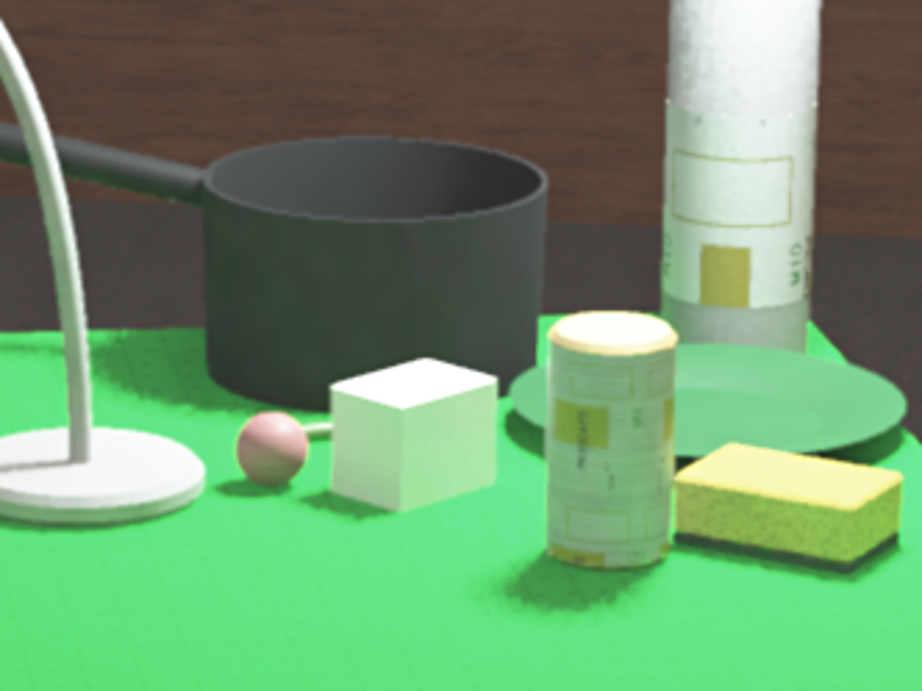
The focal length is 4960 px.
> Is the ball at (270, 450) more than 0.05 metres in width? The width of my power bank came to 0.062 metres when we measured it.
no
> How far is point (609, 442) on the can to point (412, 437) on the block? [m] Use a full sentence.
Going straight from point (609, 442) on the can to point (412, 437) on the block covers 0.15 metres.
